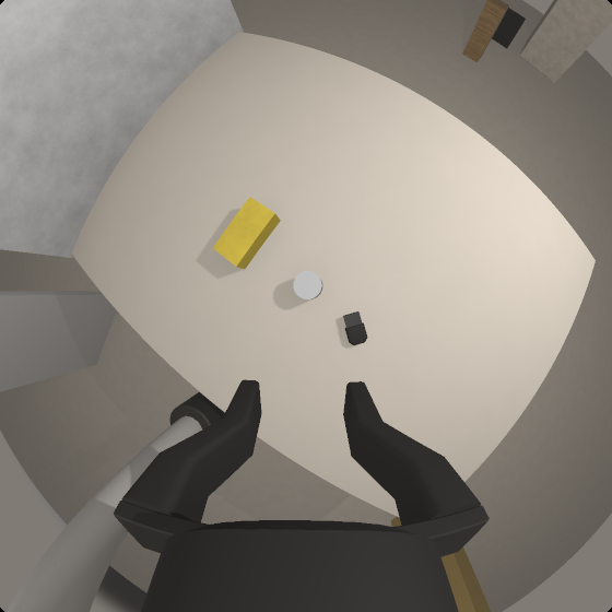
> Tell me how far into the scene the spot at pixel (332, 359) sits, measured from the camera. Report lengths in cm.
39.1 cm, roughly.
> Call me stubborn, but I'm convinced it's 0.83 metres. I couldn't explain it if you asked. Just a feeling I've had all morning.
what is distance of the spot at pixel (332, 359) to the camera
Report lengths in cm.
I'd estimate 39.1 cm.
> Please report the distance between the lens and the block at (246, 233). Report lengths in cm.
Around 36.1 cm.
